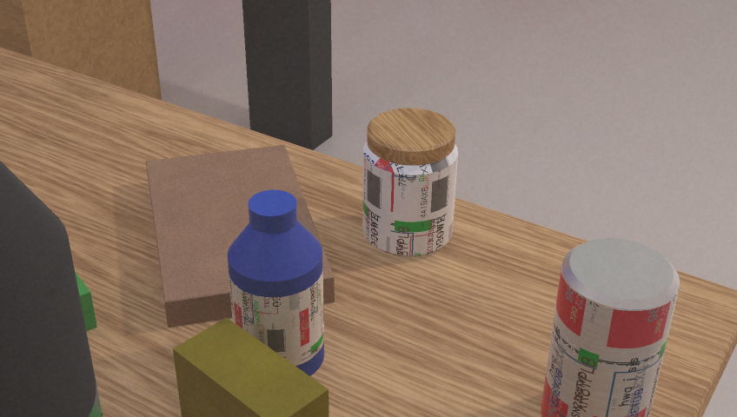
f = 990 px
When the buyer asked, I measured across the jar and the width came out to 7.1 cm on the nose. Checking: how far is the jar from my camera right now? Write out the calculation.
Actual span ≈ 7.1 cm, as given
Edges: (363, 181), (456, 183)
Span in the image = √((456 - 363)² + (183 - 181)²) = 93 px
Depth = focal length × actual span / span in the image = 990 × 7.1 / 93 = 75.6 cm
